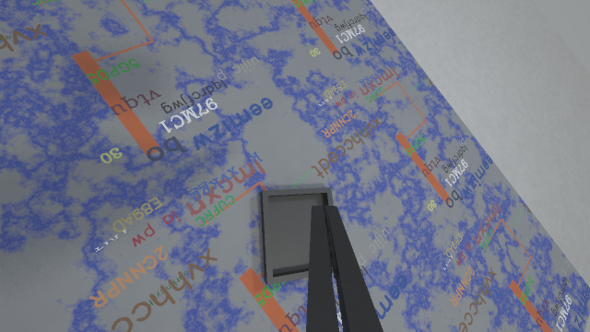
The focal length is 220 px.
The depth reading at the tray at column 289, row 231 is 24.9 centimeters.
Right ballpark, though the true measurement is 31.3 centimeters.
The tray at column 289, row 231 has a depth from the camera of 31.3 centimeters.
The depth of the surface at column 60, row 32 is 28.7 centimeters.
